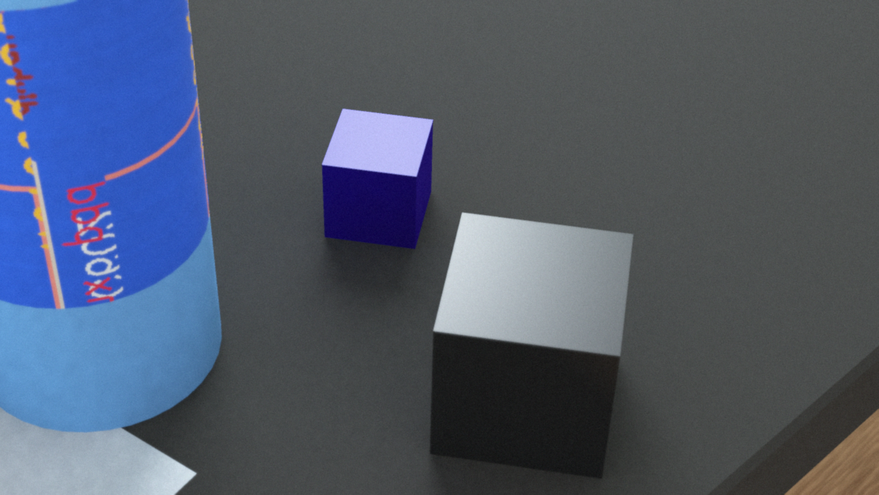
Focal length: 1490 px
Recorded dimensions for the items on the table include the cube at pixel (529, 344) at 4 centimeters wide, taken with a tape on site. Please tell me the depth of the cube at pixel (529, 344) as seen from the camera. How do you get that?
Real size: about 4.0 cm (given)
Opposite edges: (433, 331), (619, 356)
Size in pixels = sqrt((619 - 433)^2 + (356 - 331)^2) = 188 px
Depth = focal length * real size / size in pixels = 1490 * 4.0 / 188 = 31.7 cm
